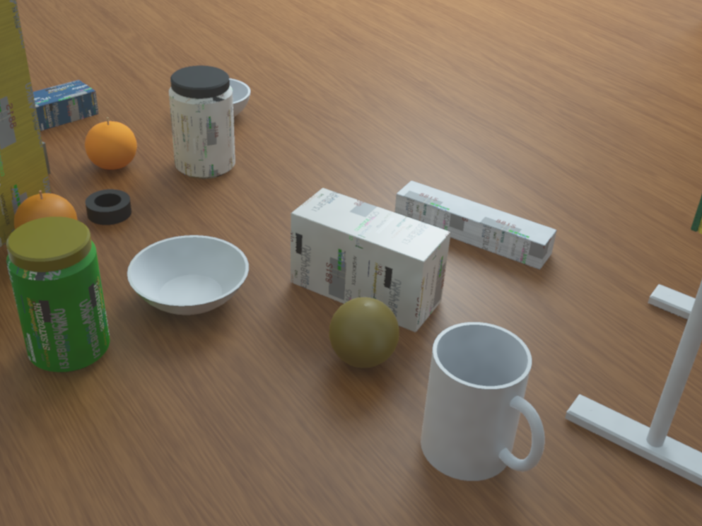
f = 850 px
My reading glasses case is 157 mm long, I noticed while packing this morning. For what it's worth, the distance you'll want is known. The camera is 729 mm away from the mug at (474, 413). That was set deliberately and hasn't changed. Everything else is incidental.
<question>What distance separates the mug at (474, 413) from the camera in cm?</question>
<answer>In camera coordinates, the mug at (474, 413) has a depth of 72.9 centimeters.</answer>
